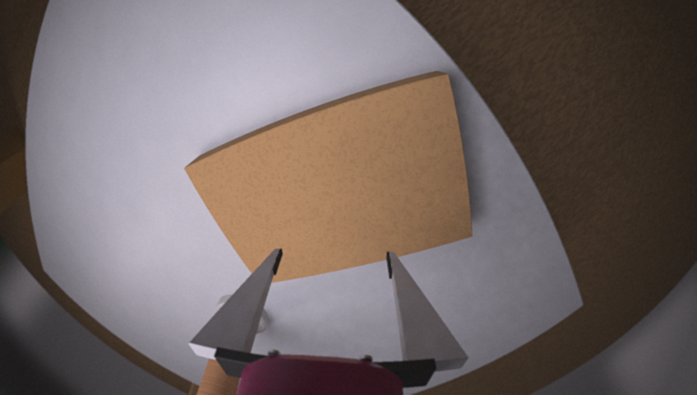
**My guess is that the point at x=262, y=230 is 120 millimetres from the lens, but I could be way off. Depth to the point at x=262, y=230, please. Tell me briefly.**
About 267 millimetres.

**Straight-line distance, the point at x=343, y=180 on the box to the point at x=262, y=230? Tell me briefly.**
Somewhere around 102 millimetres.

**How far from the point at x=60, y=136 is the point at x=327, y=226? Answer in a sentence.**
I'd say 457 millimetres.

